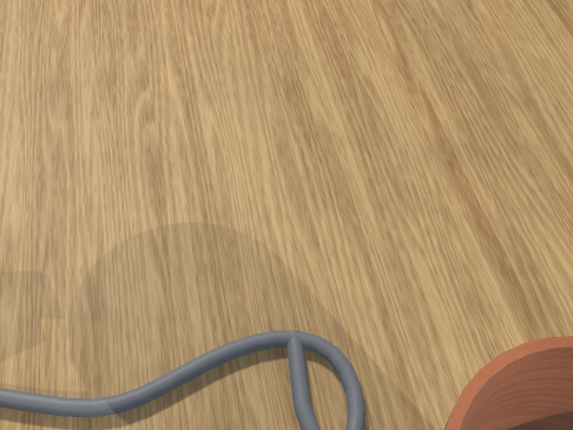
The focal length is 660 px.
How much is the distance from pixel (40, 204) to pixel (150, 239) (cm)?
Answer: 5.5 cm
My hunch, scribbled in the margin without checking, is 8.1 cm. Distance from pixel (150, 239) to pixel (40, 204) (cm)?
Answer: 5.5 cm
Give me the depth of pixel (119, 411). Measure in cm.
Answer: 24.7 cm
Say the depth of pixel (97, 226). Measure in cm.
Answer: 30.3 cm
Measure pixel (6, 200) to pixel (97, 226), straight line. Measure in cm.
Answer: 4.5 cm
